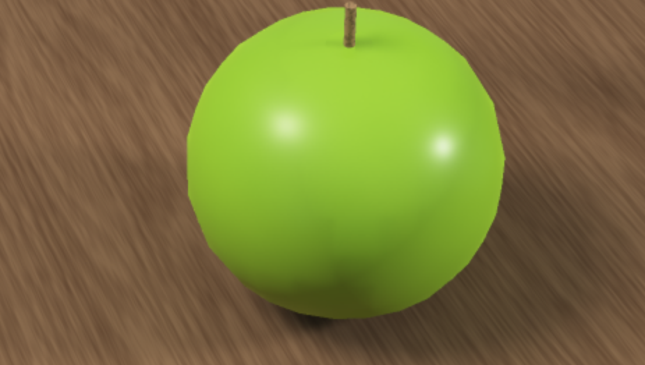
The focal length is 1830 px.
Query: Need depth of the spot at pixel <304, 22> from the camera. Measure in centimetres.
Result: about 40.4 centimetres
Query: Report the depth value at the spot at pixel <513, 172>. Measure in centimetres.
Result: about 46.7 centimetres
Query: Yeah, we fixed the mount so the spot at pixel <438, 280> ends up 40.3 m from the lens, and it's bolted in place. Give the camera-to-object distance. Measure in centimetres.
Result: That 40.3 m doesn't fit this picture. I'd estimate 40.3 centimetres.
